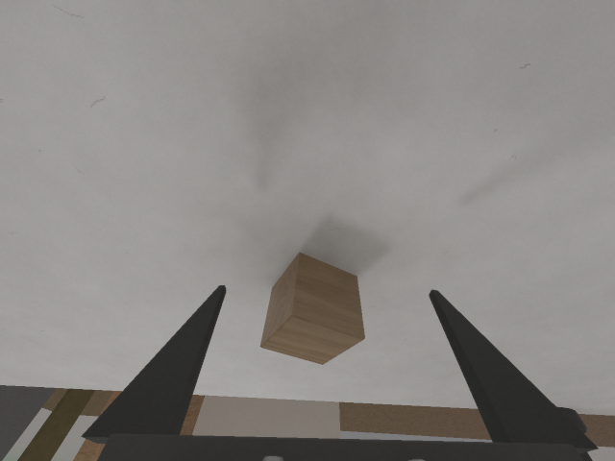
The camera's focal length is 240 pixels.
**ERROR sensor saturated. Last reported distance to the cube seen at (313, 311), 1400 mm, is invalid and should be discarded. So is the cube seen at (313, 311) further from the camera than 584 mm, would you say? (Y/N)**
N

